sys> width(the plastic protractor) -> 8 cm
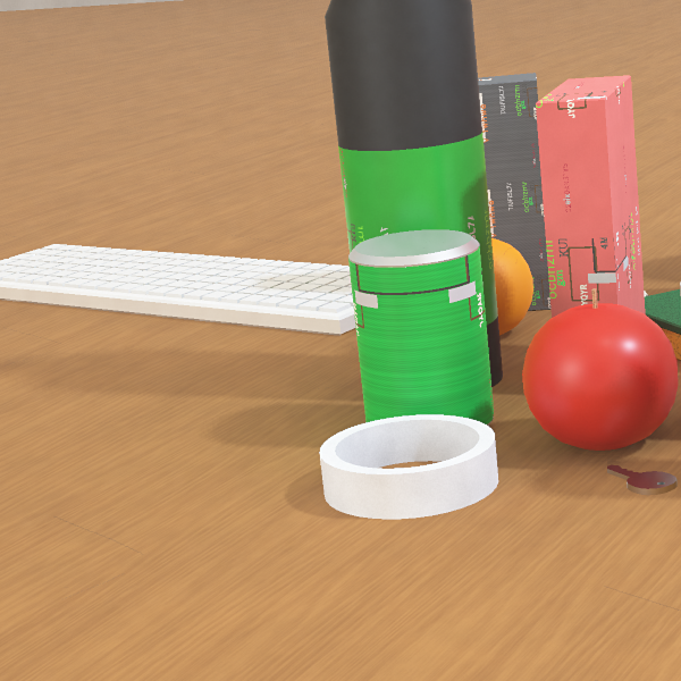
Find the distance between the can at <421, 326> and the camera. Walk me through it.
True span ≈ 7.2 cm
Edges: (357, 335), (486, 324)
Span in pixels = √((486 − 357)² + (335 − 324)²) = 129 px
Focal length ≈ 1710 px
Distance from the camera = focal length × true span ÷ span in pixels = 1710 × 7.2 ÷ 129 = 95.4 cm
